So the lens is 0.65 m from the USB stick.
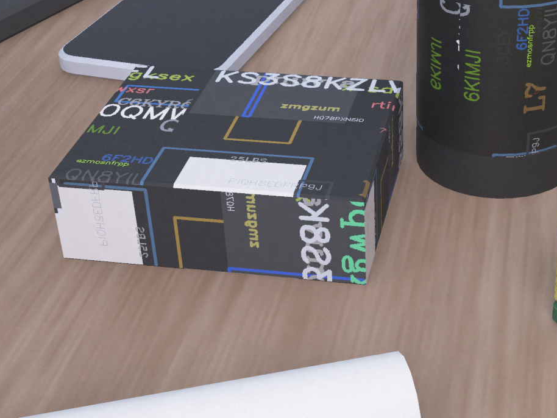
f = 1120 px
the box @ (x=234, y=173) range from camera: 0.31 m
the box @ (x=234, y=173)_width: 0.1 m
